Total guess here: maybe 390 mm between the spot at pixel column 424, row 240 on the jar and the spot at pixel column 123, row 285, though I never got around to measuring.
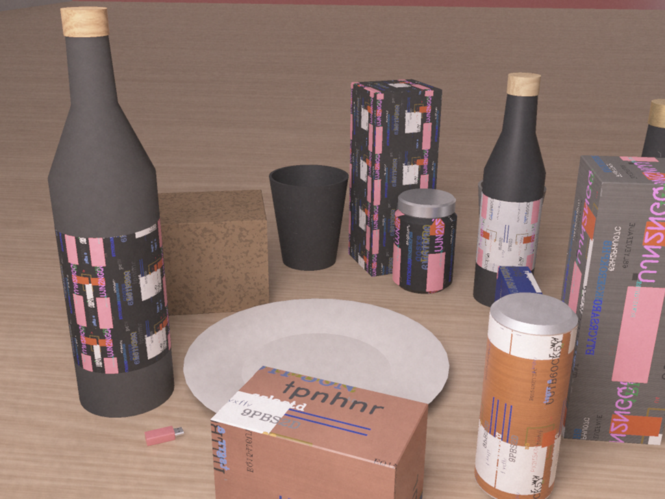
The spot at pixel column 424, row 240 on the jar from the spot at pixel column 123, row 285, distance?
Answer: ~332 mm
